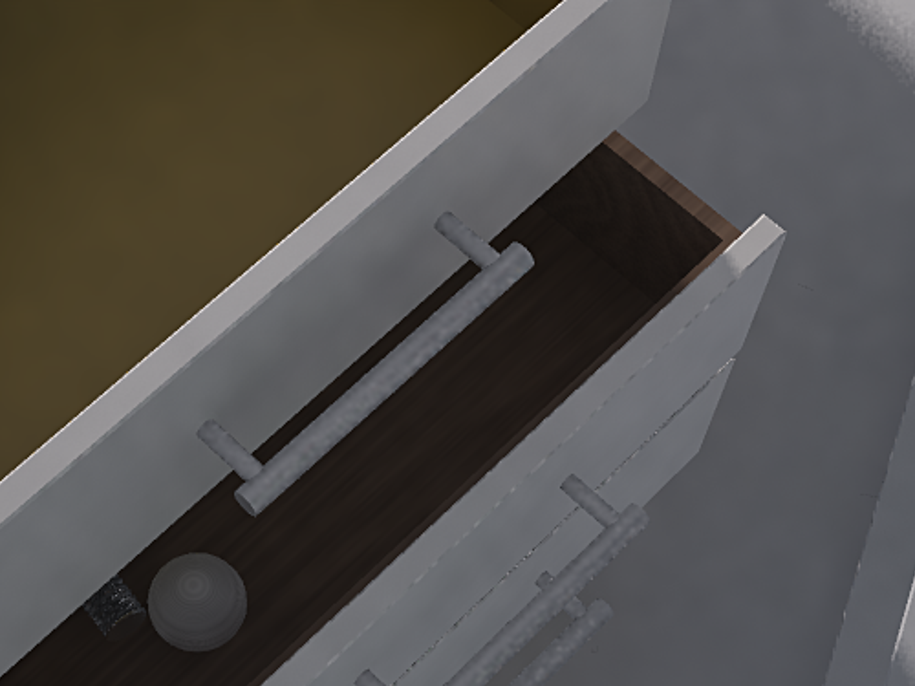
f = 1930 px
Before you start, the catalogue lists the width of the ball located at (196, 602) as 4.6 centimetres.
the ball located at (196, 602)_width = 4.6 centimetres
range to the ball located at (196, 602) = 90.8 centimetres
